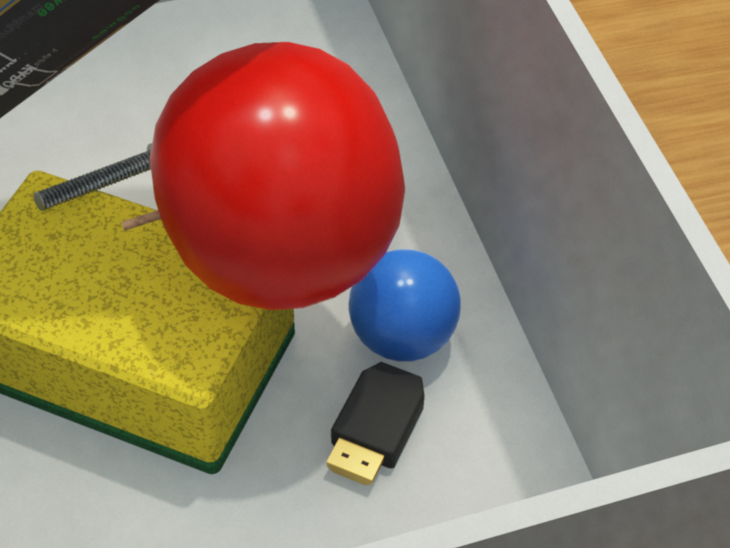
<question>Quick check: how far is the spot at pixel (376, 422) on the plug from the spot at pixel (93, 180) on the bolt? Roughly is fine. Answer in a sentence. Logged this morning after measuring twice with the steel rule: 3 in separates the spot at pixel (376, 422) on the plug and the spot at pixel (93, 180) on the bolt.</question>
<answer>A string stretched from the spot at pixel (376, 422) on the plug to the spot at pixel (93, 180) on the bolt would measure 3 in.</answer>
